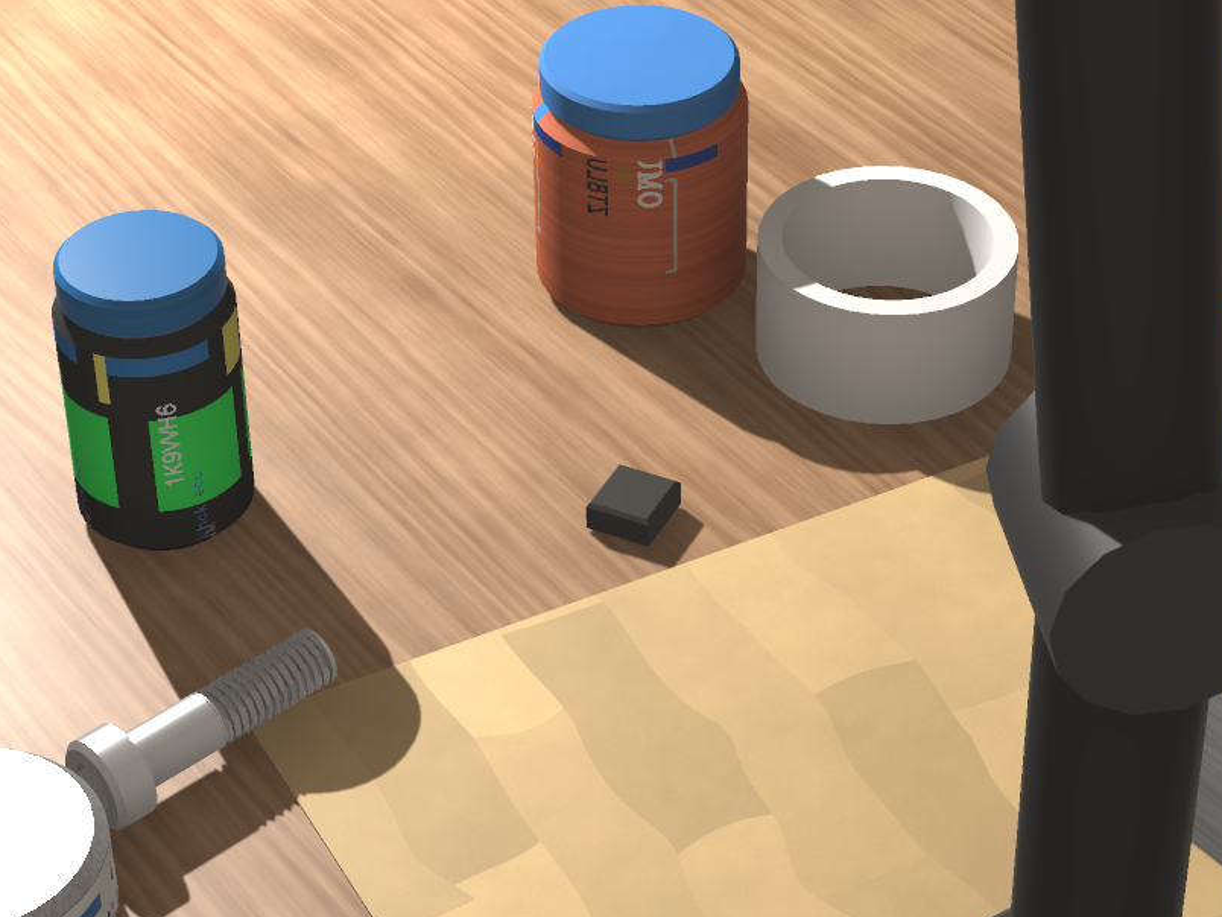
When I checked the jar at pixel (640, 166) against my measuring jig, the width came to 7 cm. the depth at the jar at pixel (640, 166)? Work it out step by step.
Real size ≈ 7.0 cm, as given
Opposite edges: (534, 166), (747, 166)
Size in the image = 747 - 534 = 213 px
Focal length ≈ 3390 px
Depth = focal length · real size / size in the image = 3390 · 7.0 / 213 = 111.4 cm
